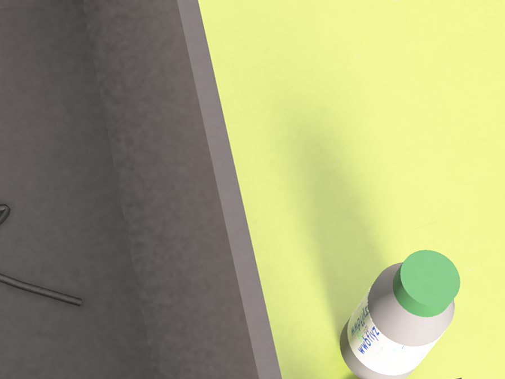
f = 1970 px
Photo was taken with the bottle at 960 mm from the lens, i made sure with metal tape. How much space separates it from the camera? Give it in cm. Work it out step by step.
Depth = 96.0 cm (from the question)
So the depth is 96.0 cm.
